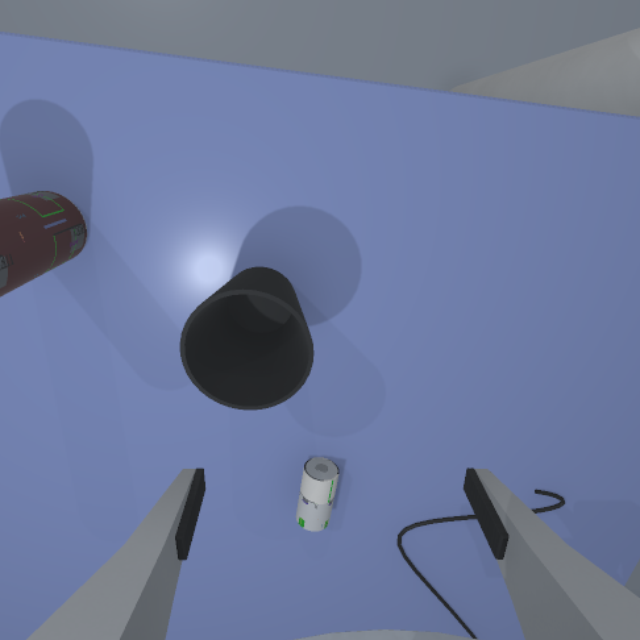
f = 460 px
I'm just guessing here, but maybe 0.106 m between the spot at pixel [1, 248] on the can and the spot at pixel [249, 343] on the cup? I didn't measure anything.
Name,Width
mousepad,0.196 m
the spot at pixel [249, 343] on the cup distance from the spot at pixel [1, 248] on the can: 0.176 m.
